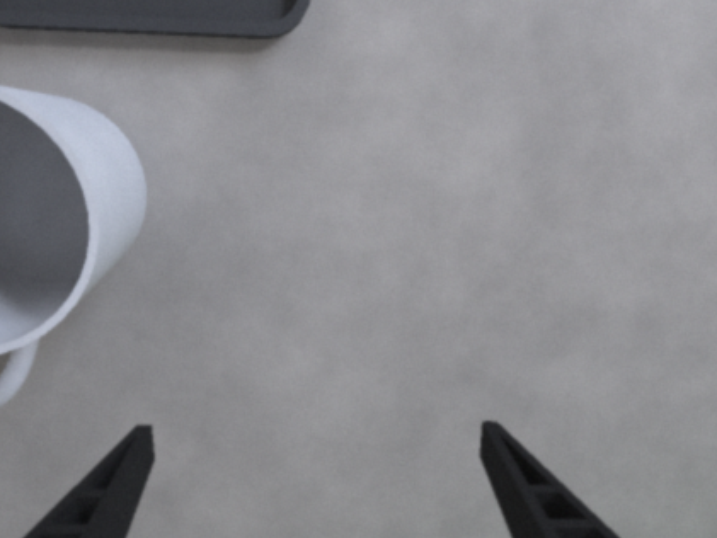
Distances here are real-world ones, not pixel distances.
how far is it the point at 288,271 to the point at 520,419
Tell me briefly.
Somewhere around 15.8 centimetres.
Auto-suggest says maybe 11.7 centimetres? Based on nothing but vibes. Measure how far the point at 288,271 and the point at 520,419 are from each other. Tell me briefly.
Approximately 15.8 centimetres.
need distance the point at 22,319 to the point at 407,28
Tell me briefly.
About 21.9 centimetres.
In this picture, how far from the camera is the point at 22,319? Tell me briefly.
Looks like 24 centimetres.
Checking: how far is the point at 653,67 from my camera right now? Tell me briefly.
The point at 653,67 sits about 34.1 centimetres away.
